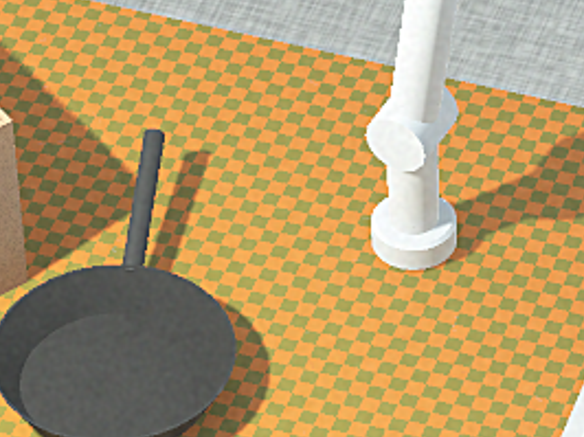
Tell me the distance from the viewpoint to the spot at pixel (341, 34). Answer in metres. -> 6.26 meters
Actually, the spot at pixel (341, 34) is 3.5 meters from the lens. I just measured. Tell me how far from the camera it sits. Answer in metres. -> 3.5 meters
